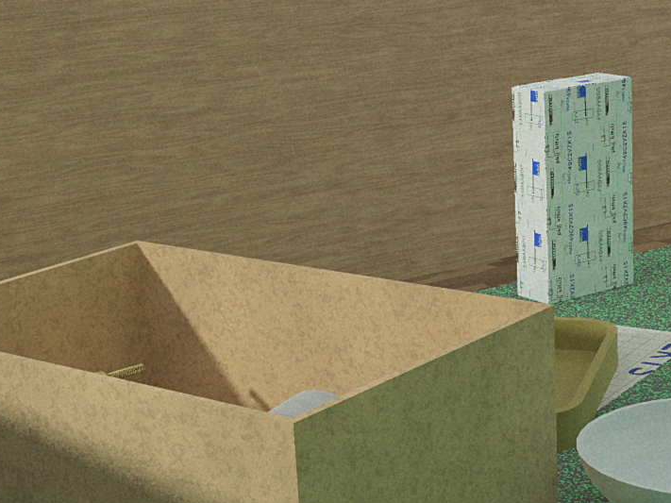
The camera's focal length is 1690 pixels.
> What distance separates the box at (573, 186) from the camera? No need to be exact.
1.3 meters.
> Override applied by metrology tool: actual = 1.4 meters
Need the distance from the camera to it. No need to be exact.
1.4 meters.
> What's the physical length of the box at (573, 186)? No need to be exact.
0.2 meters.
